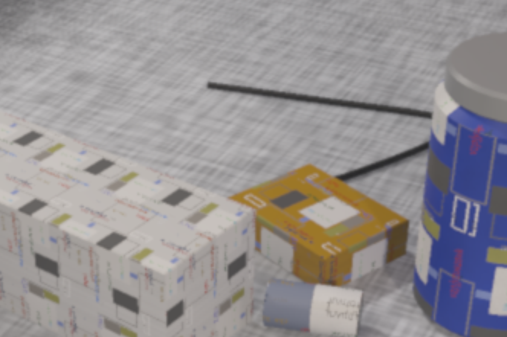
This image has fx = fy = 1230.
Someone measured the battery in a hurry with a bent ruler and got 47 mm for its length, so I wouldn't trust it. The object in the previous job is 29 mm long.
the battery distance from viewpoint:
637 mm
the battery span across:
25 mm
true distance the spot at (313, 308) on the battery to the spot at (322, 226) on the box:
74 mm
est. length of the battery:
50 mm
